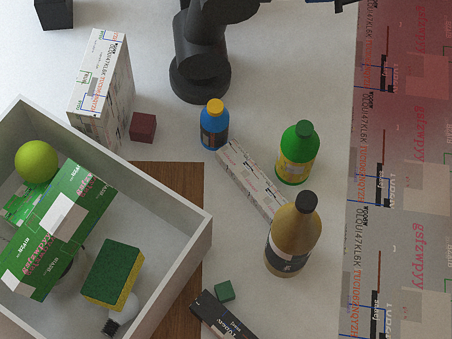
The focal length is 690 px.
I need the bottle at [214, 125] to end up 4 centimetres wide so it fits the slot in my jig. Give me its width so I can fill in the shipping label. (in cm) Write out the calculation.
Distance ≈ 125.4 cm
Edge pixels: (200, 124), (228, 124)
Apparent size = 228 - 200 = 28 px
Physical size = distance · apparent size / focal length = 125.4 · 28 / 690 = 5.1 cm
